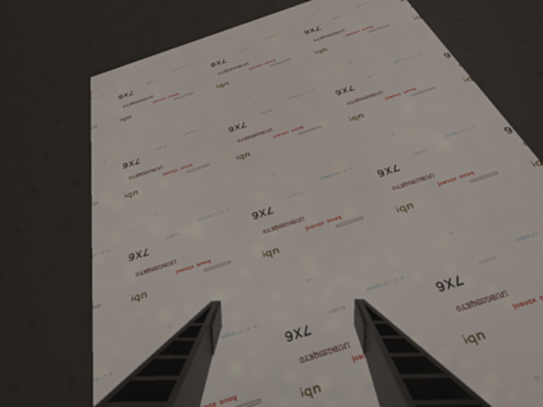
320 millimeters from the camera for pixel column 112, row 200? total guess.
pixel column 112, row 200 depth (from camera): 259 millimeters
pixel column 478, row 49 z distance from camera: 265 millimeters
